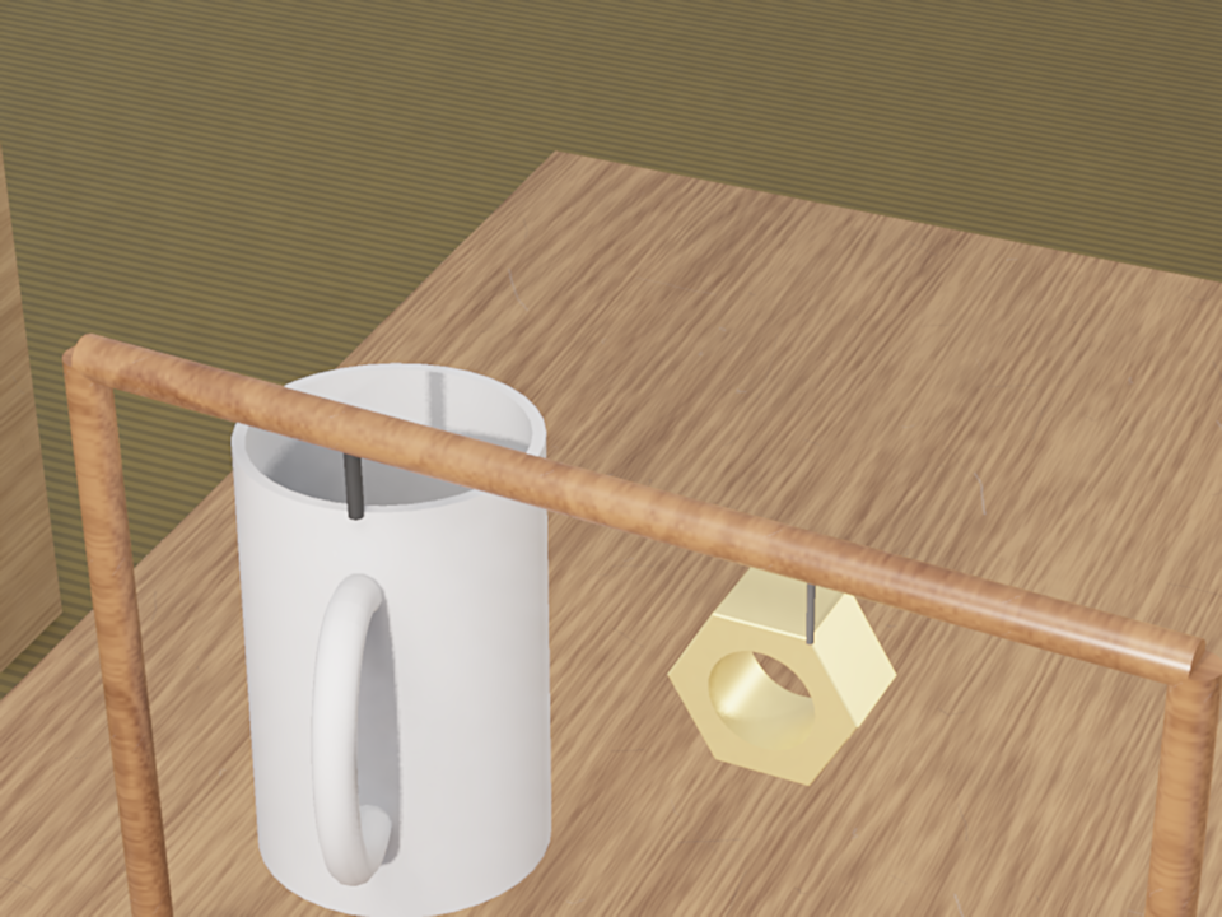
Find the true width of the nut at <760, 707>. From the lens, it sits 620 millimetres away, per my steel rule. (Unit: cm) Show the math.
Depth = 62.0 cm, as given
Edge pixels: (708, 620), (854, 730)
Size in the image = sqrt((854 - 708)^2 + (730 - 620)^2) = 183 px
Focal length ≈ 3210 px
Physical size = depth * size in the image / focal length = 62.0 * 183 / 3210 = 3.5 cm
